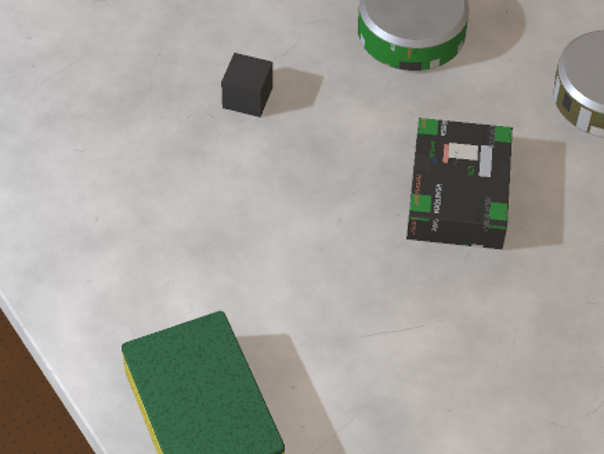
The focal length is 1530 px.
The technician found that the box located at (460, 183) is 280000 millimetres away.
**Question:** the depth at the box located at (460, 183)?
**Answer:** 280000 millimetres can't be right. It looks like about 1087 millimetres.

